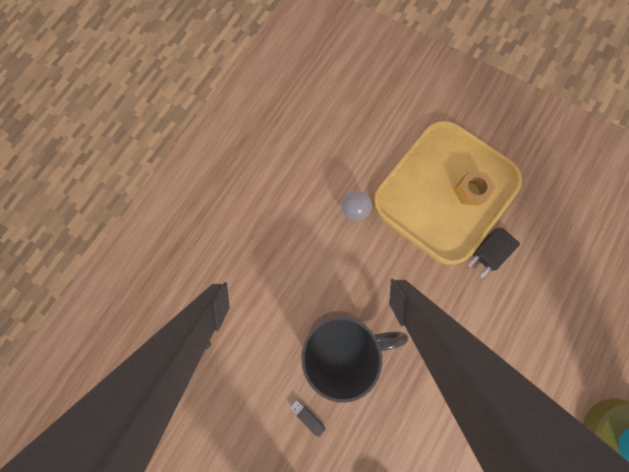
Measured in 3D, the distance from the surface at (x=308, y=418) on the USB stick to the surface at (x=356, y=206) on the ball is 26.2cm.
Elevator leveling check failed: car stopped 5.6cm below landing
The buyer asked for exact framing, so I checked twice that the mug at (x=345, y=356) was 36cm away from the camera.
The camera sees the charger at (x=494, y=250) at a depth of 36.1cm.
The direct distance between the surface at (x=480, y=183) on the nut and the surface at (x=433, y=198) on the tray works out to 6.1cm.
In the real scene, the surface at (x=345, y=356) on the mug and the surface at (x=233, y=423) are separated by 16cm, point to point.
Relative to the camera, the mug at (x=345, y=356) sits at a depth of 36cm.
